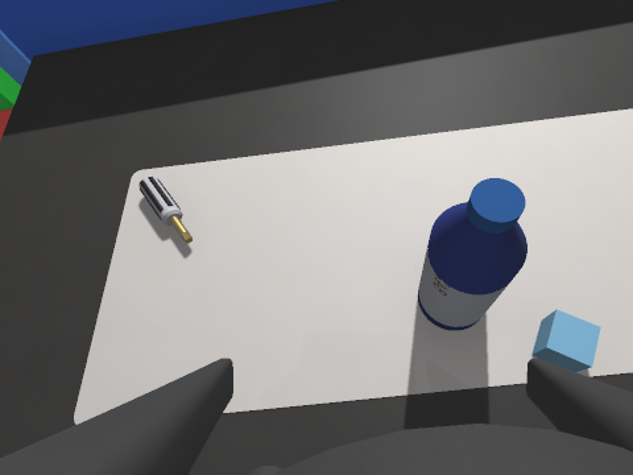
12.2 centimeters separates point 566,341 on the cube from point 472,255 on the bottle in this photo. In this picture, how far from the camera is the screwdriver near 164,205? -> Approx. 37.2 centimeters.
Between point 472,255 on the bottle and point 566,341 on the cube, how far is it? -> 12.2 centimeters.
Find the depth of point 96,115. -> Approx. 48.2 centimeters.
